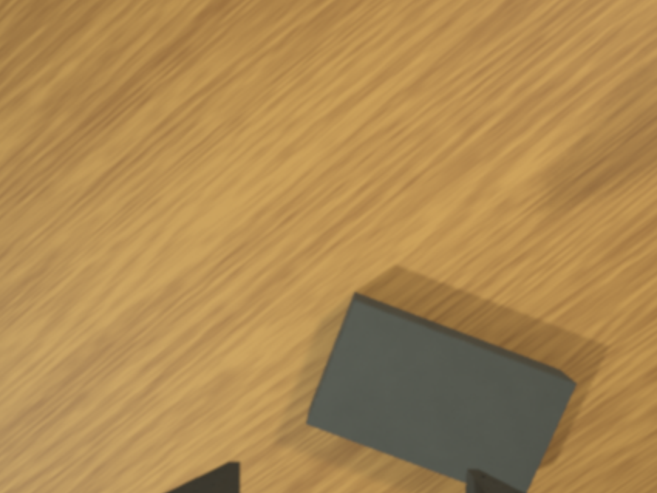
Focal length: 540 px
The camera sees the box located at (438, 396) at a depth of 27.2 cm.
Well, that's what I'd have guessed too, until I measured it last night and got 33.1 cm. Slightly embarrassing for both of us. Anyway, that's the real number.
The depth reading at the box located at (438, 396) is 33.1 cm.
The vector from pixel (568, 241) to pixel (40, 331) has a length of 35.5 cm.
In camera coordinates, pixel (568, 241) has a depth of 34.9 cm.
